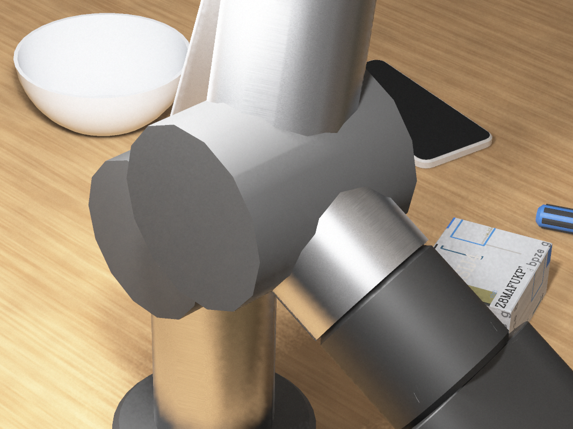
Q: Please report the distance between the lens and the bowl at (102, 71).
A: around 1.43 m
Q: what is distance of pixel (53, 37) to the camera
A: around 1.412 m
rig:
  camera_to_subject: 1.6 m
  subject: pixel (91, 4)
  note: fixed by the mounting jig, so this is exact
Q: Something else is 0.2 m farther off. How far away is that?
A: 1.8 m
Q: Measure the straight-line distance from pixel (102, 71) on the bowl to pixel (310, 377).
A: around 0.418 m
